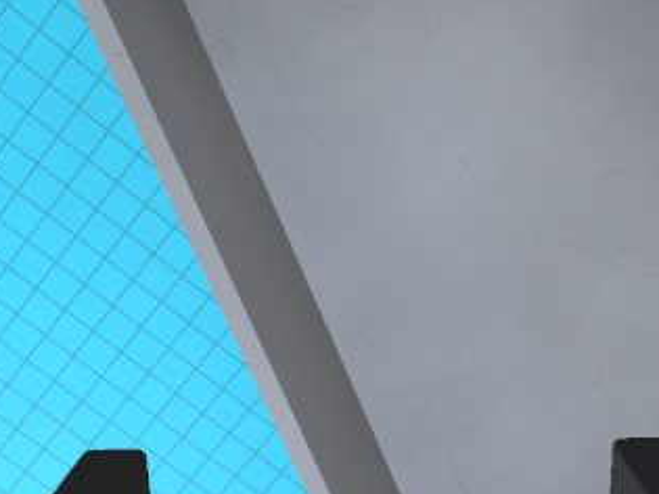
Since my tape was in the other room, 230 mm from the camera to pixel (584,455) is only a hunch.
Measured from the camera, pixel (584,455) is 204 mm away.
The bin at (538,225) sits 194 mm from the camera.
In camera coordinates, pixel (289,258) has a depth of 192 mm.
